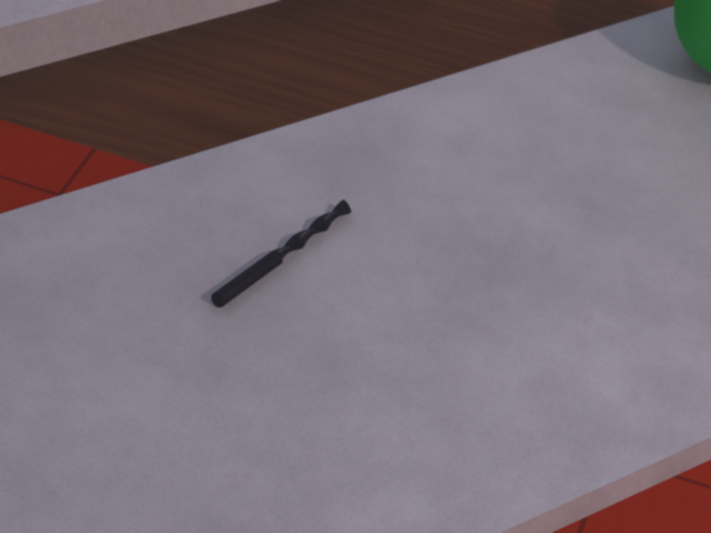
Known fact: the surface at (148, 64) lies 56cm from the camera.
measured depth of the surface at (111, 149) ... 53cm
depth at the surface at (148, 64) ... 56cm
